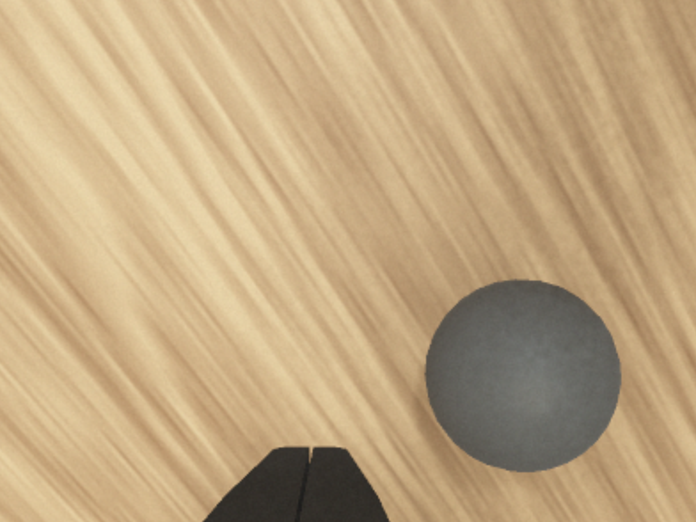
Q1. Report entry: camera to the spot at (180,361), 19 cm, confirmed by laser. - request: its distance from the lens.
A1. 19 cm

